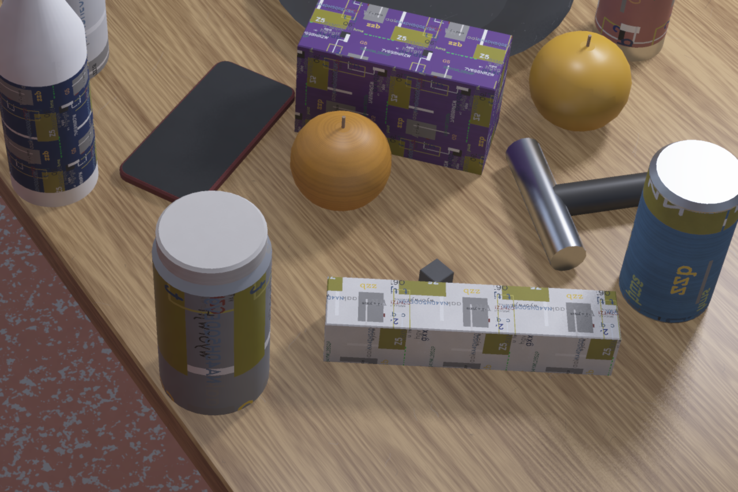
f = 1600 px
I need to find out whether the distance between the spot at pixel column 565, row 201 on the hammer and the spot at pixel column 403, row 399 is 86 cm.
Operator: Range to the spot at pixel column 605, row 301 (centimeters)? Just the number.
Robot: 107.4
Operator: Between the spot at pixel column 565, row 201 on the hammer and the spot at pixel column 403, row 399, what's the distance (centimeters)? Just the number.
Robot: 20.6
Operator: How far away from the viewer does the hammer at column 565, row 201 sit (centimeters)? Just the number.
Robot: 116
